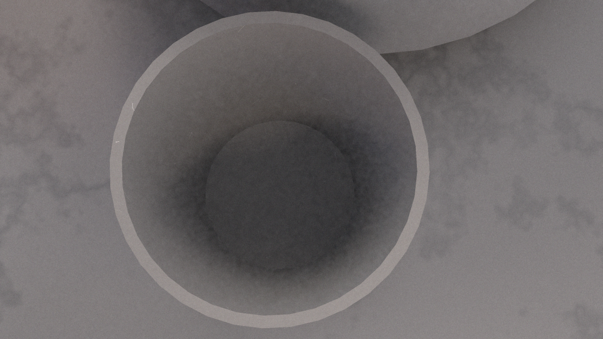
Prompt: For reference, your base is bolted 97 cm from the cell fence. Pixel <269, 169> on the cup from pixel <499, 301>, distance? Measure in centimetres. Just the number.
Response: 8.7

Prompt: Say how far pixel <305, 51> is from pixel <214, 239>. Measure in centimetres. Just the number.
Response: 7.6

